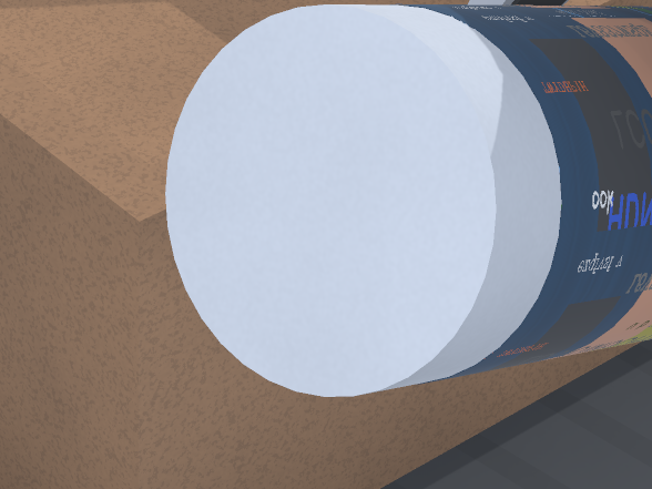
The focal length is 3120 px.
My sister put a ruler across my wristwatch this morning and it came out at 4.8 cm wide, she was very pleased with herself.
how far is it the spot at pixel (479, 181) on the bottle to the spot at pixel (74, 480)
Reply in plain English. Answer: In the real scene, the spot at pixel (479, 181) on the bottle and the spot at pixel (74, 480) are separated by 13.7 cm, point to point.
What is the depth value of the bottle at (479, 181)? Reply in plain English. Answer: The bottle at (479, 181) is at a depth of 34.3 cm.
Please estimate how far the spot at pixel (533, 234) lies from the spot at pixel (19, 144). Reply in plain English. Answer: Measured in 3D, the distance from the spot at pixel (533, 234) to the spot at pixel (19, 144) is 10.9 cm.
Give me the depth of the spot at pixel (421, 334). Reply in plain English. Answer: The spot at pixel (421, 334) sits 34.8 cm from the camera.
